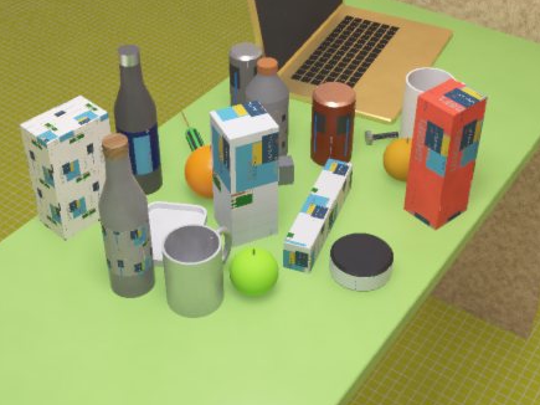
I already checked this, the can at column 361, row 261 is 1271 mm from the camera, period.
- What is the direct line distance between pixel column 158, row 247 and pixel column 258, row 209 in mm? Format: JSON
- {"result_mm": 166}
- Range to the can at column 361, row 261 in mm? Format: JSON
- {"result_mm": 1271}
